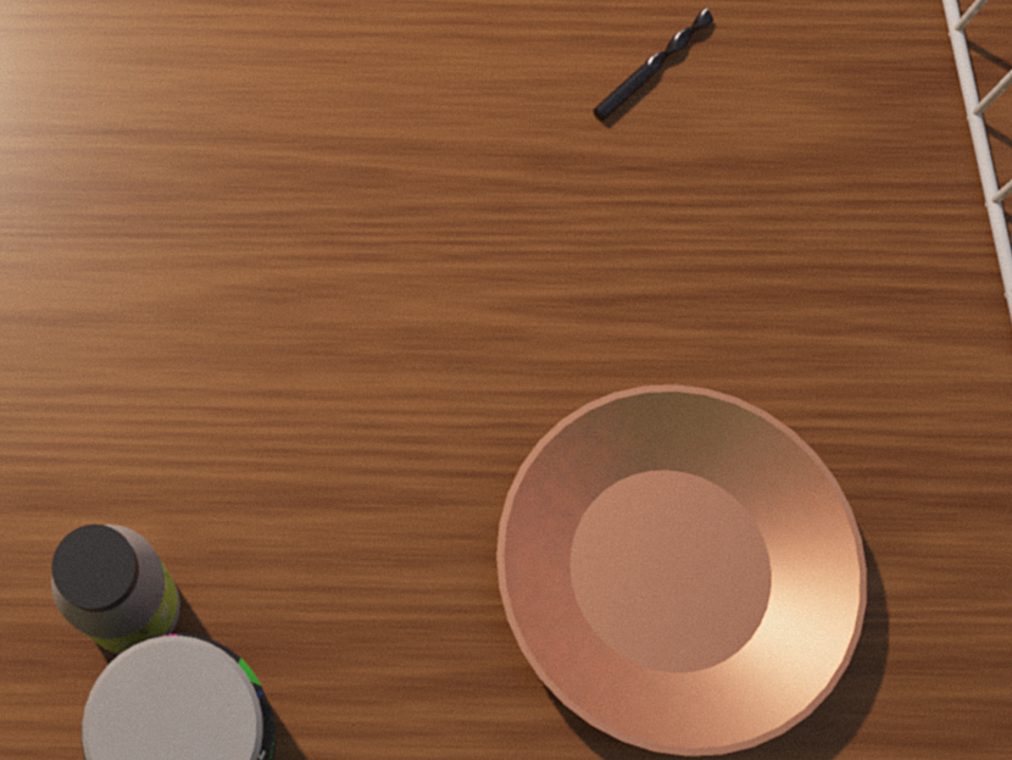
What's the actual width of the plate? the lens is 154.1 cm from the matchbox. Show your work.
Depth ≈ 64.2 cm
Edge pixels: (546, 435), (817, 706)
Span in the image = sqrt((817 - 546)^2 + (706 - 435)^2) = 383 px
Focal length ≈ 1520 px
Actual span = depth * span in the image / focal length = 64.2 * 383 / 1520 = 16.2 cm
